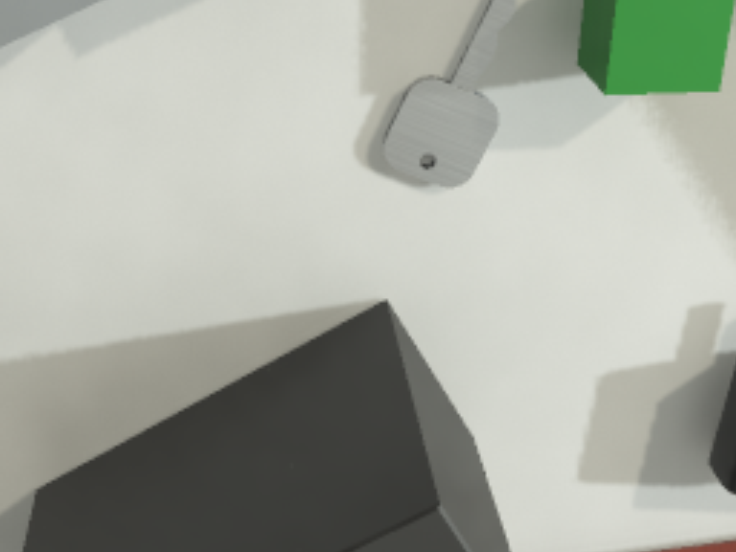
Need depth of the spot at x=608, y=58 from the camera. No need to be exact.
~0.28 m
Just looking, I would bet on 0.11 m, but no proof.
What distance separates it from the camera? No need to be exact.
~0.28 m
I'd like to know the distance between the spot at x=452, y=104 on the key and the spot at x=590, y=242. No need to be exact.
~0.05 m
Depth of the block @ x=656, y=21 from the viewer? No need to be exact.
~0.28 m
